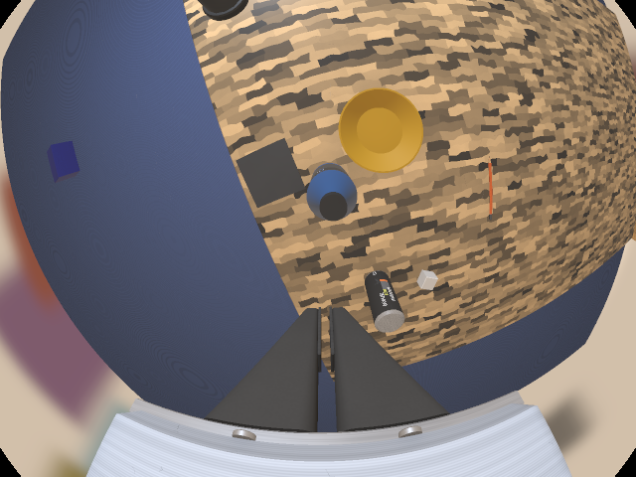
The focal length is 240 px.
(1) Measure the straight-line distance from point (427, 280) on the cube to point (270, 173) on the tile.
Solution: 14.8 inches.
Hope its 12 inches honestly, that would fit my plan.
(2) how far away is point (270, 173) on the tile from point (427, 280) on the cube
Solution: 14.8 inches.
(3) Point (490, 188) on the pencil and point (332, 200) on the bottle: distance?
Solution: 14.8 inches.
